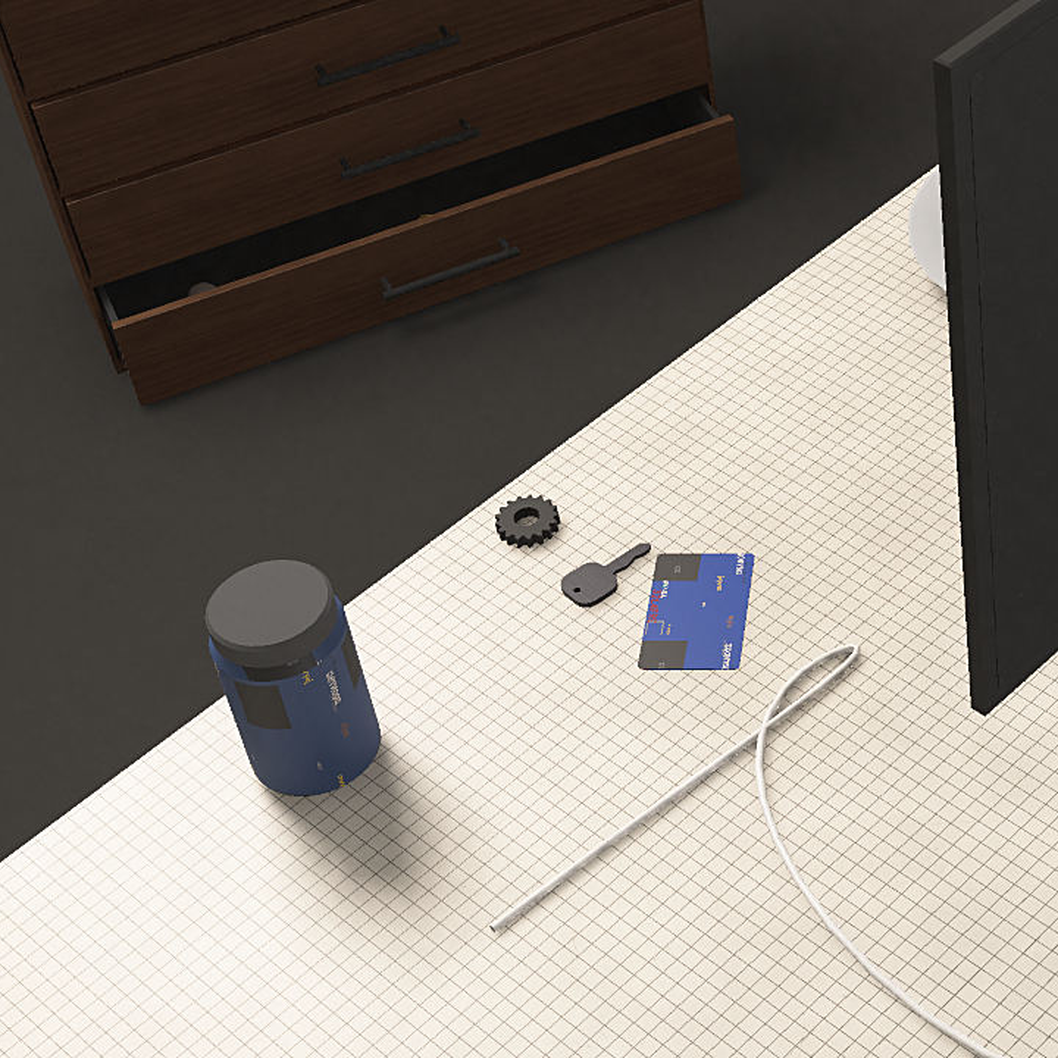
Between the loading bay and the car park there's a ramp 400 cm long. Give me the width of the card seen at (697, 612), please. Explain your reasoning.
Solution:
Depth ≈ 135.7 cm
Endpoints: (649, 604), (745, 618)
Span in the image = √((745 - 649)² + (618 - 604)²) = 97 px
Focal length ≈ 2540 px
Physical span = depth × span in the image / focal length = 135.7 × 97 / 2540 = 5.2 cm
